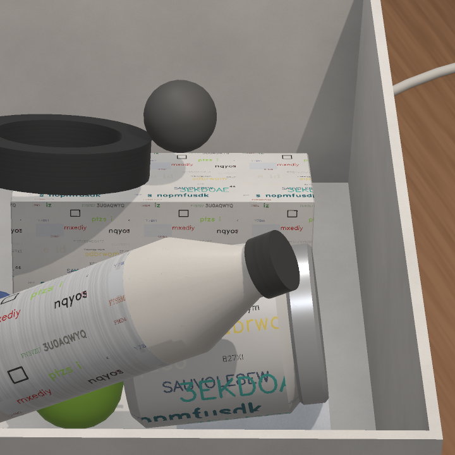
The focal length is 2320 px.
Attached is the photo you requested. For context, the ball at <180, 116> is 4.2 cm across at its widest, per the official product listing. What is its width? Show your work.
True span = 4.2 cm (as stated)
There's nothing to calculate: the width is 4.2 cm.
